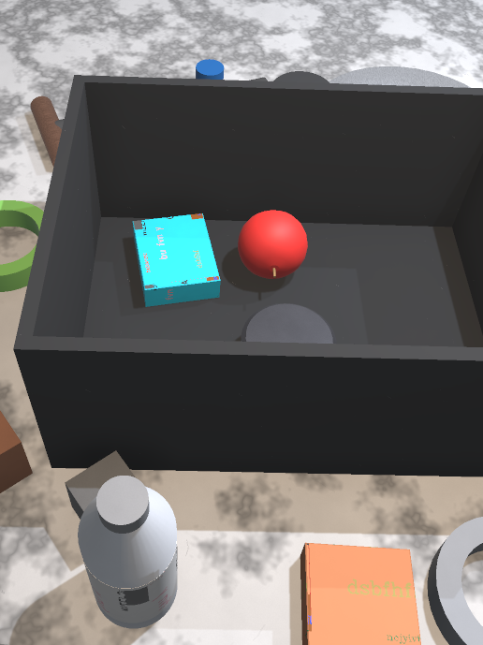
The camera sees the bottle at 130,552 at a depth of 42.3 centimeters.
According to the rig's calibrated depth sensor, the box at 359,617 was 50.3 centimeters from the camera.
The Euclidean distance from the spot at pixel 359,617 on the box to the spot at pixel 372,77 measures 67.1 centimeters.
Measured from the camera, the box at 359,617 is 50.3 centimeters away.
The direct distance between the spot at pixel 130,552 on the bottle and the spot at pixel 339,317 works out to 34.6 centimeters.
